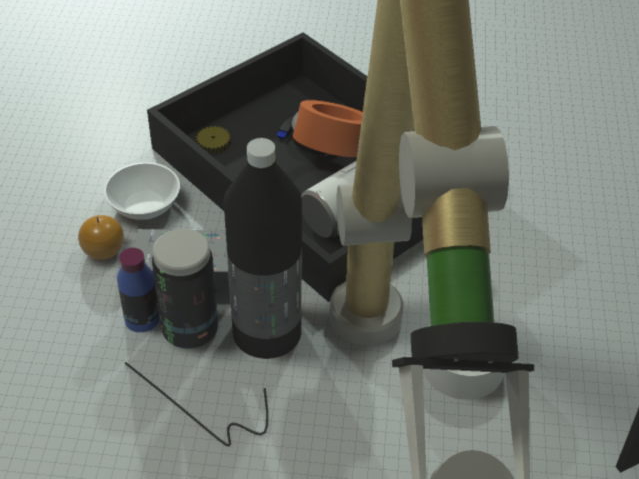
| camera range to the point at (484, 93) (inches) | 67 |
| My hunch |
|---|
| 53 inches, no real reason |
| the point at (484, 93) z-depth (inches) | 67 |
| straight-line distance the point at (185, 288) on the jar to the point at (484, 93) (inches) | 27 |
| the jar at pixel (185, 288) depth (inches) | 49 |
